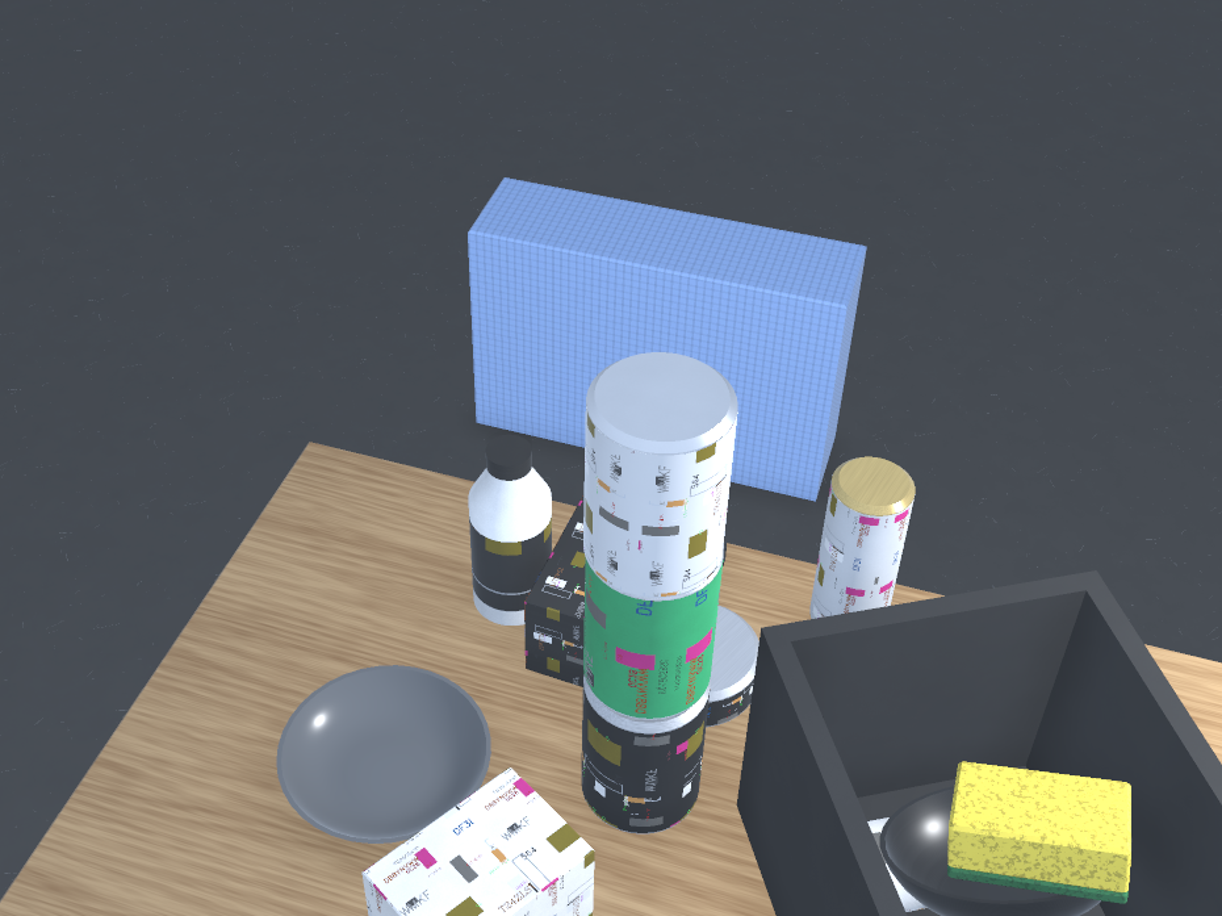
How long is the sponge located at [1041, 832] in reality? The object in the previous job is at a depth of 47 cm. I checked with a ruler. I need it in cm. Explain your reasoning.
Depth ~ 75.7 cm
Edge pixels: (950, 820), (1130, 843)
Size in the image = sqrt((1130 - 950)**2 + (843 - 820)**2) = 181 px
Focal length ~ 1540 px
Physical size = depth * size in the image / focal length = 75.7 * 181 / 1540 = 8.9 cm
